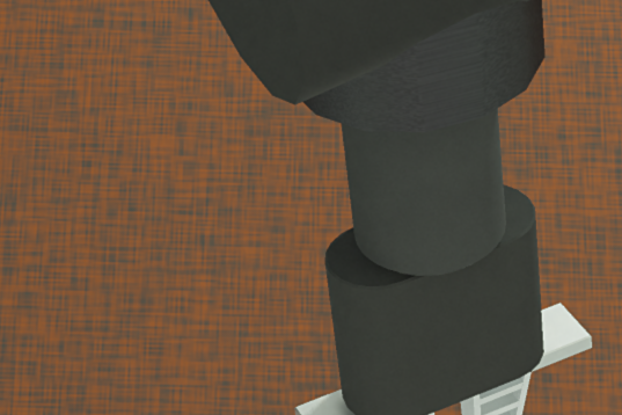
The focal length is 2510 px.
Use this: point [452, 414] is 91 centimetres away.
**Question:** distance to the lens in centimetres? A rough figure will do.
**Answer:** 91 centimetres

